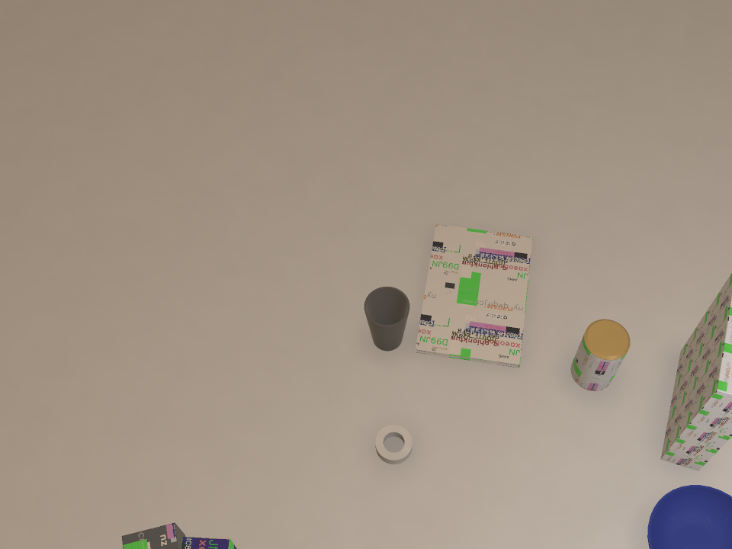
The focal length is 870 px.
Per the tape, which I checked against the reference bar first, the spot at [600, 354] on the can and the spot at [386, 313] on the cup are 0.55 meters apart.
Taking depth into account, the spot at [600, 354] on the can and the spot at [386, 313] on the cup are 0.55 meters apart.
